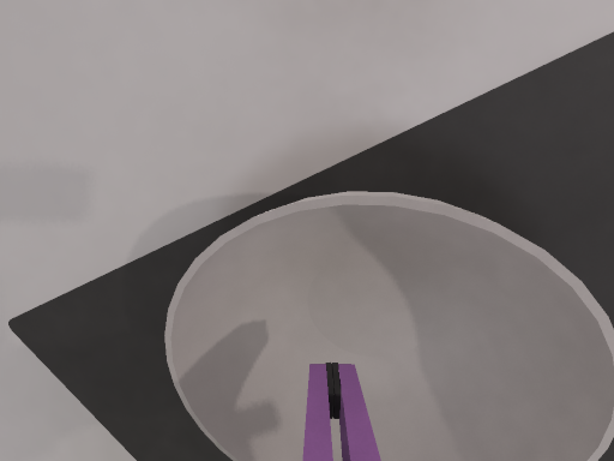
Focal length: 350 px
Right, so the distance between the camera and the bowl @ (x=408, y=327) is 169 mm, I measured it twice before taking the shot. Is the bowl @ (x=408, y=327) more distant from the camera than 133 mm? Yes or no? yes
